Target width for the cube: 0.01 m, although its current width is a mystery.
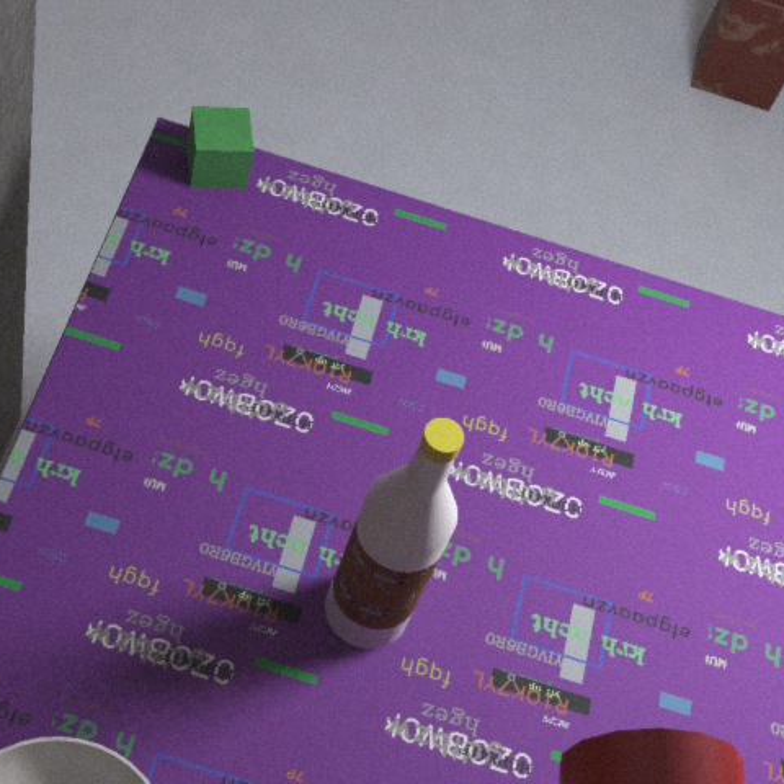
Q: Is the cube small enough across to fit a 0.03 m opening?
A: No
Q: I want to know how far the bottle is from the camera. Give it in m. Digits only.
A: 1.3
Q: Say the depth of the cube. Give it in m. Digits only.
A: 1.66
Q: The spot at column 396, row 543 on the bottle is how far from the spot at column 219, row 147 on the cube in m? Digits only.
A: 0.54
